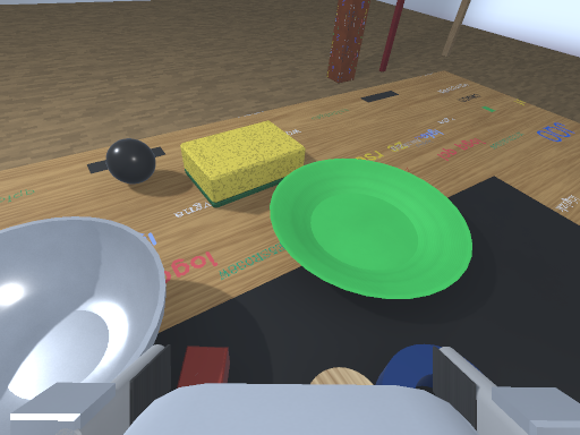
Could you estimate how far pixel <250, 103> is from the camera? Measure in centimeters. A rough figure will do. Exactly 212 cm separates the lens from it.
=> 212
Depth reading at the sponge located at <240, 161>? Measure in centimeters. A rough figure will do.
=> 33
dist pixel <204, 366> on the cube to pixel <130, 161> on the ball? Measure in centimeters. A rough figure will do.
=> 22
